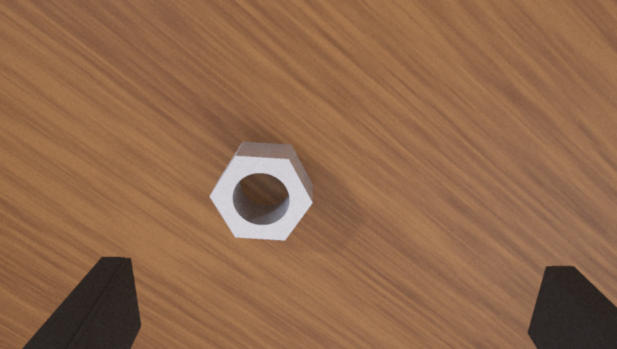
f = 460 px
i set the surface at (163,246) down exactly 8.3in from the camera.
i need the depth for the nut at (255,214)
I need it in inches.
Depth: 7.6in.
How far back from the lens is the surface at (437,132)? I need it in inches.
Depth: 7.4in.
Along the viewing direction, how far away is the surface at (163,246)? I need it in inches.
Using the given value, 8.3in.
